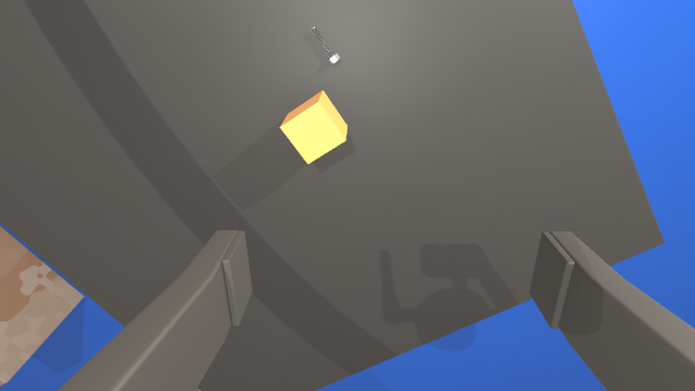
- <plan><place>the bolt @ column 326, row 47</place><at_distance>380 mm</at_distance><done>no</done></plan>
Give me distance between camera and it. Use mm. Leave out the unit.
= 403
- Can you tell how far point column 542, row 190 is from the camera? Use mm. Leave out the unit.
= 472
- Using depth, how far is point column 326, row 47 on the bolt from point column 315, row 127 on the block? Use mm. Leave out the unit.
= 80
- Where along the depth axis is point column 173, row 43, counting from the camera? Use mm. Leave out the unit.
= 413
